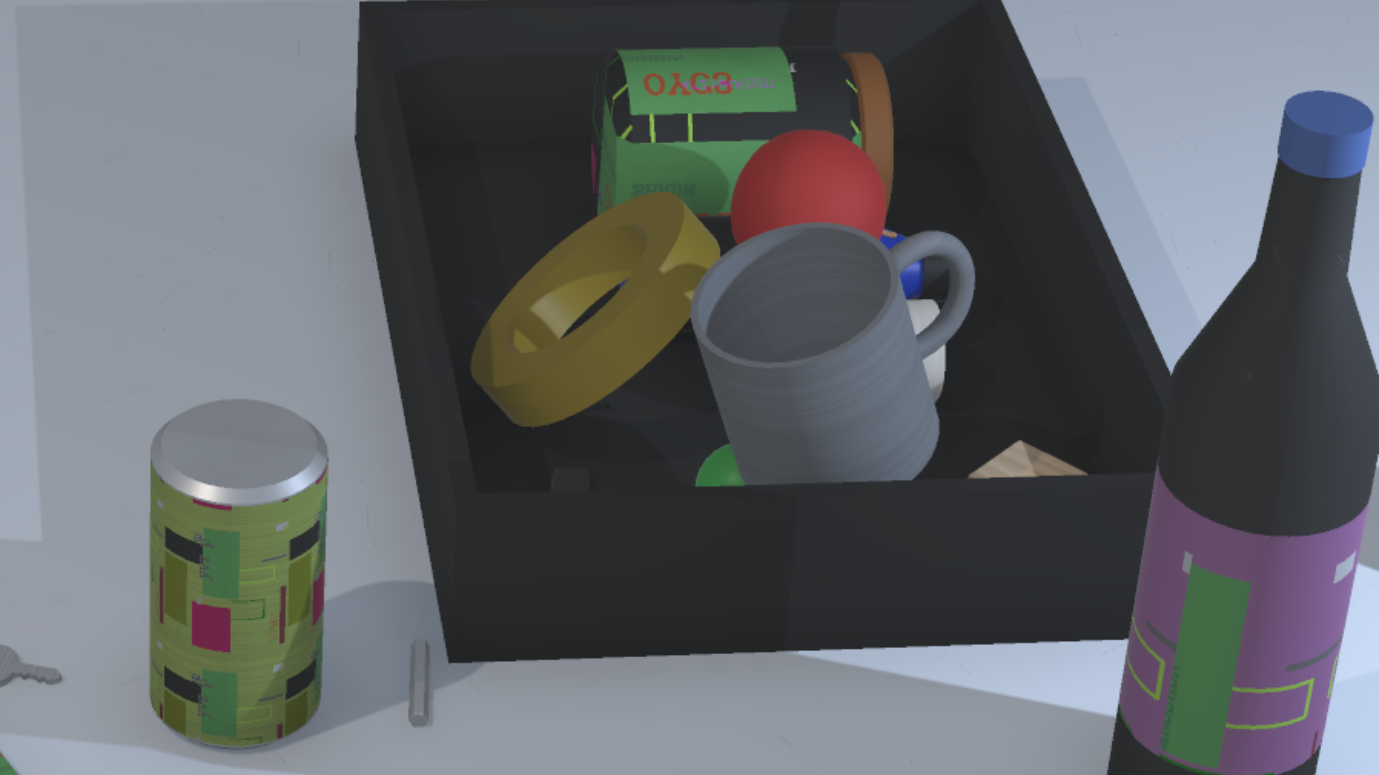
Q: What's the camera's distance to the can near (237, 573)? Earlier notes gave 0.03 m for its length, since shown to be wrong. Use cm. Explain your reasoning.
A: Actual size ~ 13.3 cm
Edge pixels: (237, 748), (239, 399)
Apparent size = sqrt((239 - 237)**2 + (748 - 399)**2) = 349 px
Focal length ~ 4210 px
Distance = focal length * actual size / apparent size = 4210 * 13.3 / 349 = 160.4 cm
